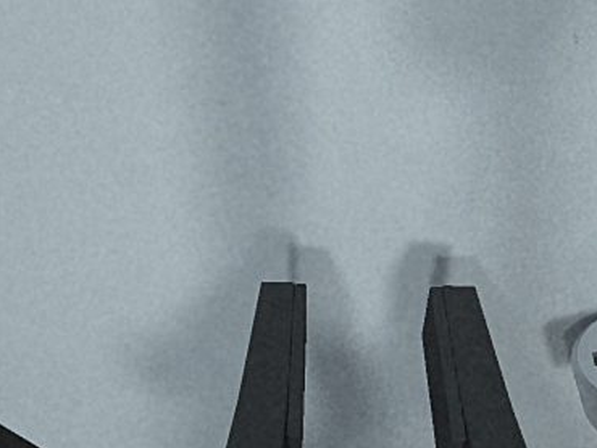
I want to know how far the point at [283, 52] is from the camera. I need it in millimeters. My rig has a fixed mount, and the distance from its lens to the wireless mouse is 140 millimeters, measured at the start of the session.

Approximately 138 millimeters.

